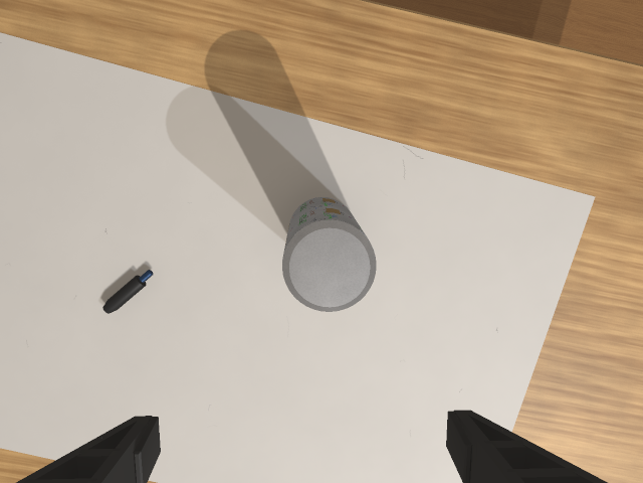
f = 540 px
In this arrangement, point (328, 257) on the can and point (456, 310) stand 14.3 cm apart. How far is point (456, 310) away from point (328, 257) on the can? 14.3 cm
